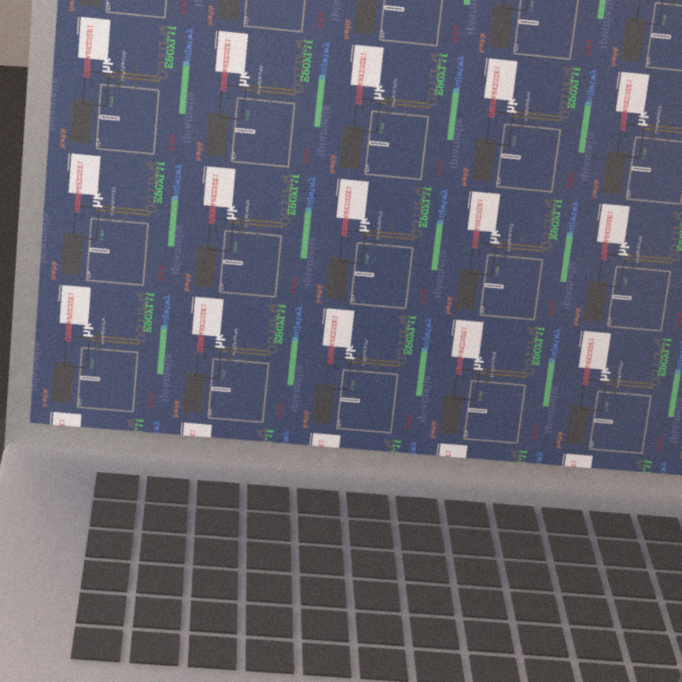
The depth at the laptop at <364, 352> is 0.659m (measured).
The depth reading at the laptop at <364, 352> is 0.659m.
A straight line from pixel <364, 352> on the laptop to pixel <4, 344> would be 1.74m long.
